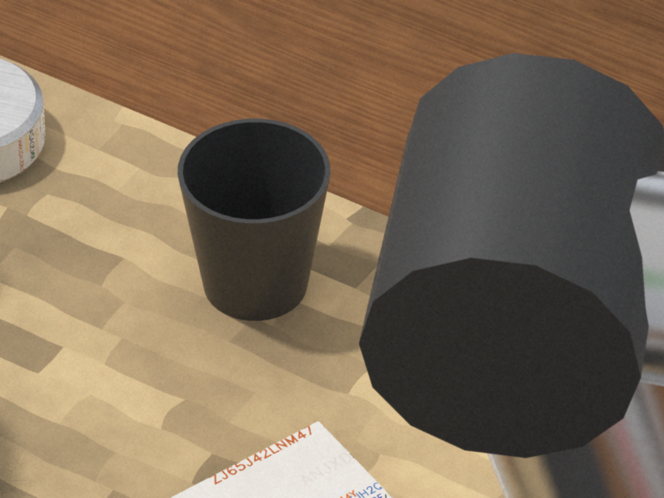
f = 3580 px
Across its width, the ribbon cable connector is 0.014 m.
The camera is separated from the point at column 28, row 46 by 3.2 m.
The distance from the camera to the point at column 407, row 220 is 1.4 m.
